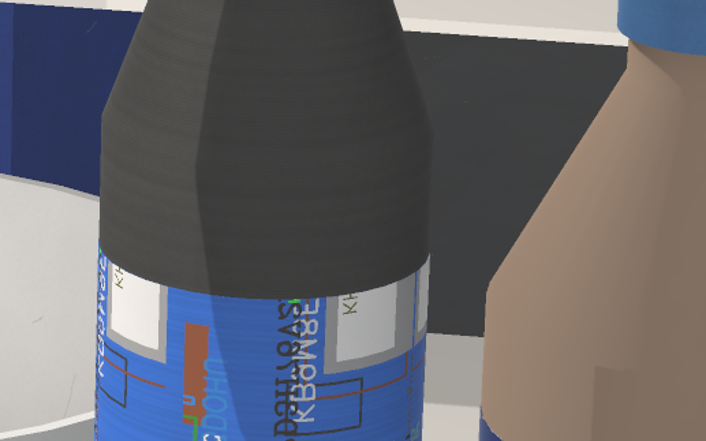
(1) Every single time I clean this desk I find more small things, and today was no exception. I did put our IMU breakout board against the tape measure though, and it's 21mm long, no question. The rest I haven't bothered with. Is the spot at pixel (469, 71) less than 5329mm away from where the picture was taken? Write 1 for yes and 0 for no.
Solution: 1
